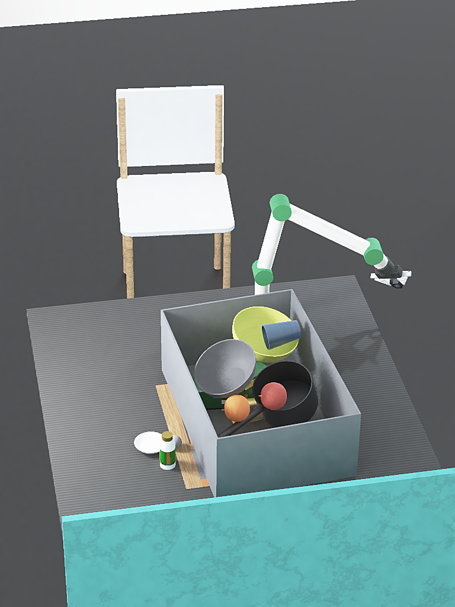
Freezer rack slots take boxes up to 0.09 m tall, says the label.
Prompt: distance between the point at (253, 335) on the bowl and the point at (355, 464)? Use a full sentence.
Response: The straight-line distance between the point at (253, 335) on the bowl and the point at (355, 464) is 0.54 m.

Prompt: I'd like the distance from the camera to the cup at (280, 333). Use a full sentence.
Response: The z-distance from the camera to the cup at (280, 333) is 4.7 m.

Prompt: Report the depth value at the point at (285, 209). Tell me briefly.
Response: The scene depth at the point at (285, 209) is 4.83 m.

